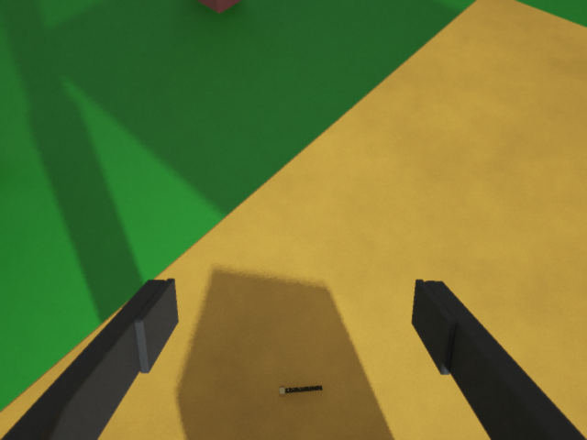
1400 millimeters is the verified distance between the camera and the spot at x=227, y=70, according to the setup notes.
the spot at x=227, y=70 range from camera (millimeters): 1400
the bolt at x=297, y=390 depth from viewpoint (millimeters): 177
